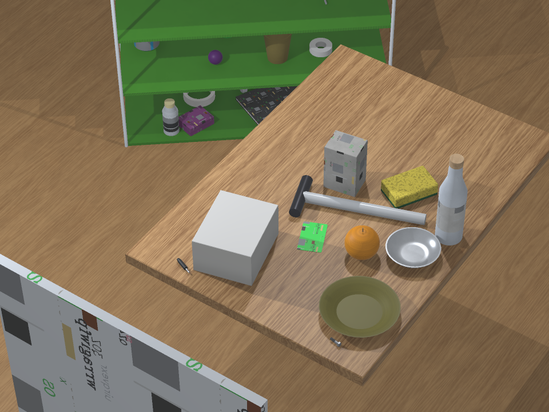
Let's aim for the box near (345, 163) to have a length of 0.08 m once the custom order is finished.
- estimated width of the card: 0.05 m
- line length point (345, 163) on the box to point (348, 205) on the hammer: 0.09 m
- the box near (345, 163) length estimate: 0.14 m
